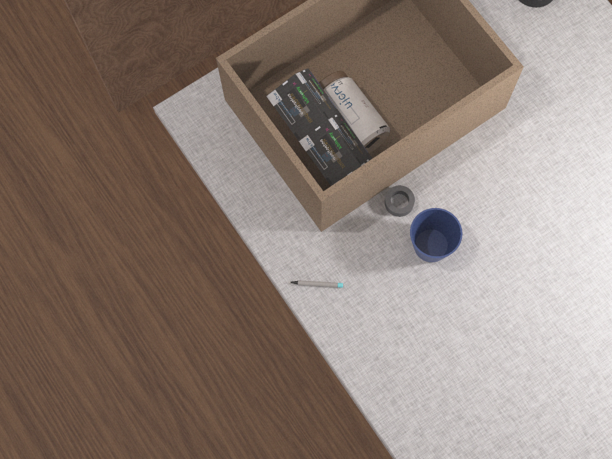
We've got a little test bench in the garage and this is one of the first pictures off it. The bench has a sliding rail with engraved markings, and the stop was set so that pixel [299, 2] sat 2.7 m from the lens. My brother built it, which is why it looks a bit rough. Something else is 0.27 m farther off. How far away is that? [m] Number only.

2.97

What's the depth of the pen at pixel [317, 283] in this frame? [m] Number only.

1.76

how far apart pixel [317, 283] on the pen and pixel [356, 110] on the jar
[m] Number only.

0.3

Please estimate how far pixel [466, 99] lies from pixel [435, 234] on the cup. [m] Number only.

0.25

